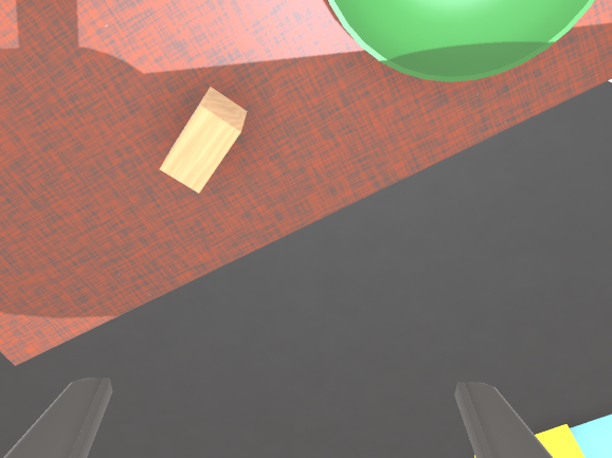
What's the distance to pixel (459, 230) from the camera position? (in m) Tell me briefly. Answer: Maybe 1.131 m.
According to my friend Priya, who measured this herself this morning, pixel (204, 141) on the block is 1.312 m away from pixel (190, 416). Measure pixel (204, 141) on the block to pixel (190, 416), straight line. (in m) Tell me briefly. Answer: I get 1.312 m.
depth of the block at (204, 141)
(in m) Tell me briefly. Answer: 0.363 m.
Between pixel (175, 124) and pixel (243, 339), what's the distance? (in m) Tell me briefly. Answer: 1.04 m
